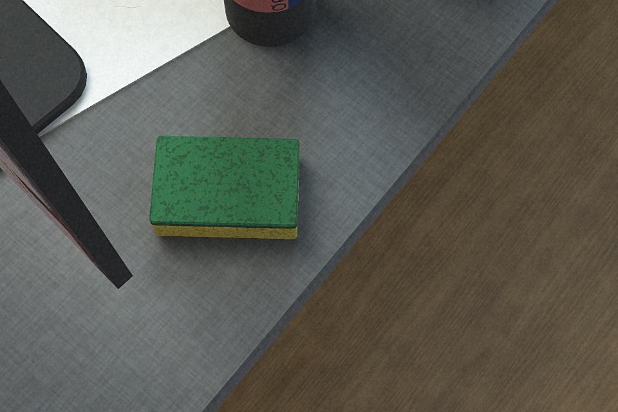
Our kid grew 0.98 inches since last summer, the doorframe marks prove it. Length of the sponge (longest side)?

3.3 inches

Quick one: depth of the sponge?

19.3 inches

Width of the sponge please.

2.3 inches

